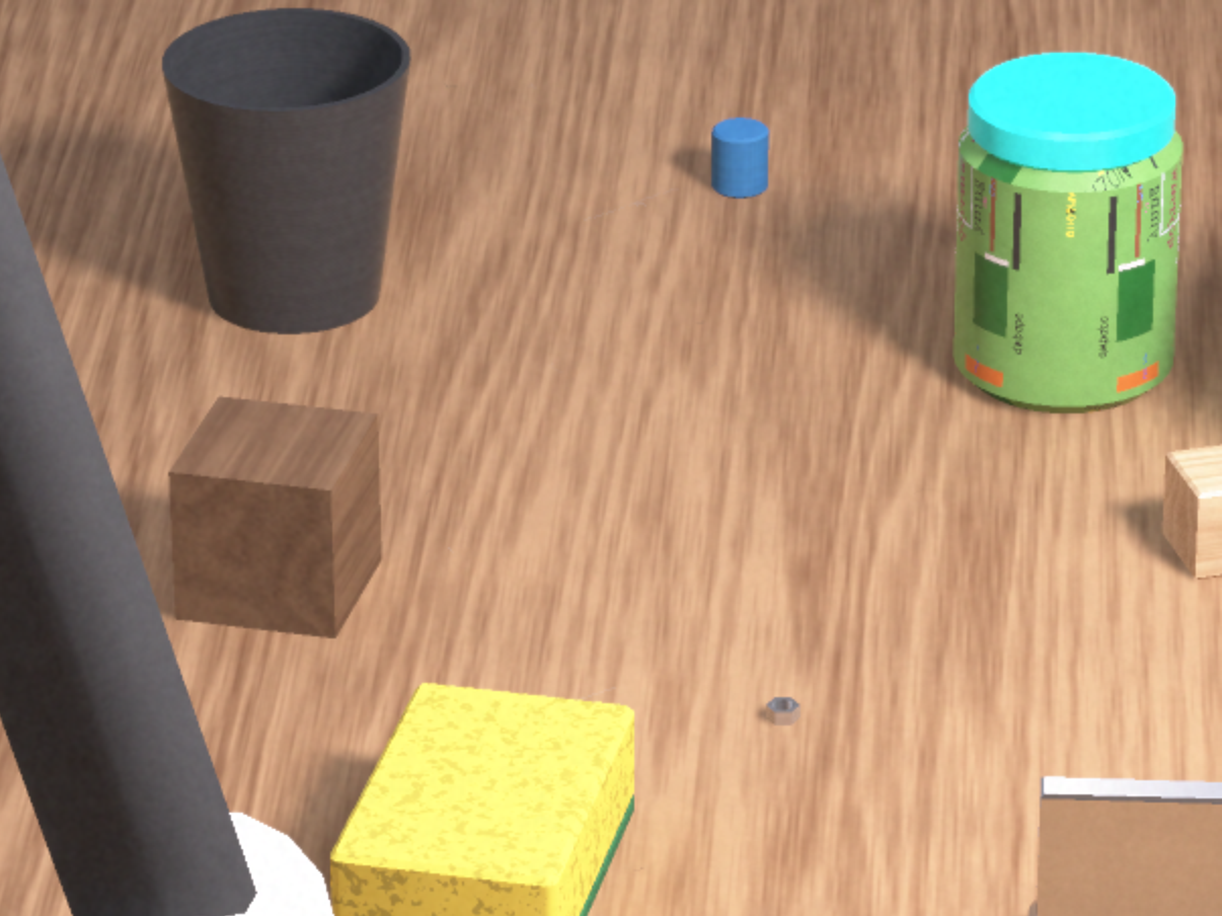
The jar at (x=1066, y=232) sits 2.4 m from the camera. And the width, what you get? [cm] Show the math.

Depth = 240.0 cm (from the question)
Opposite edges: (957, 228), (1178, 237)
Size in the image = √((1178 − 957)² + (237 − 228)²) = 221 px
Focal length ≈ 6280 px
Physical size = depth × size in the image ÷ focal length = 240.0 × 221 ÷ 6280 = 8.4 cm
